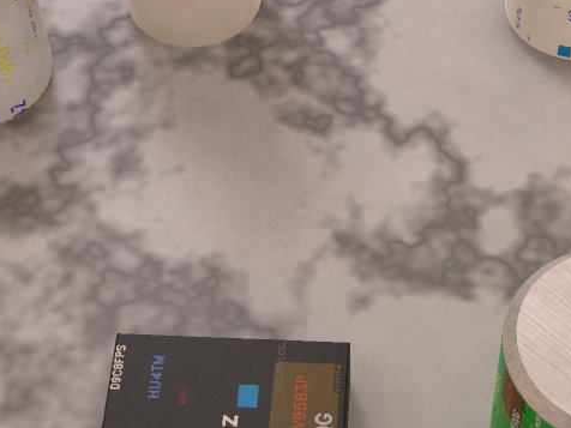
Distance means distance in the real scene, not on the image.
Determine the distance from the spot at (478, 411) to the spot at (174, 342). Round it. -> About 12 cm.
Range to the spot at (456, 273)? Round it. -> That's 64 cm.
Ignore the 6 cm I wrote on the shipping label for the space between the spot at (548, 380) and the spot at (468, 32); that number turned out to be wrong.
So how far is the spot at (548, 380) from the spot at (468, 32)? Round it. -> Roughly 27 cm in a straight line.
